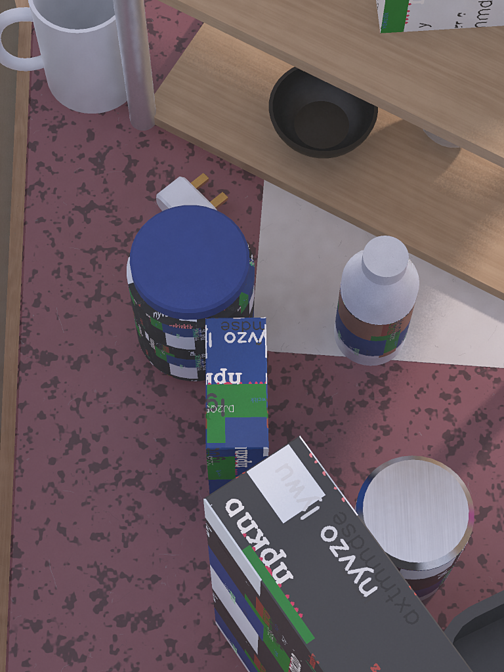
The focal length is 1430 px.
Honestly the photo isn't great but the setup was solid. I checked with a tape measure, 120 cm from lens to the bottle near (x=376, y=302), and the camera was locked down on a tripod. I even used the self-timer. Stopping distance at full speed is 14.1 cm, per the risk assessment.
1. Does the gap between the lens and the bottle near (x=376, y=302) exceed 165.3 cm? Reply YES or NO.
NO
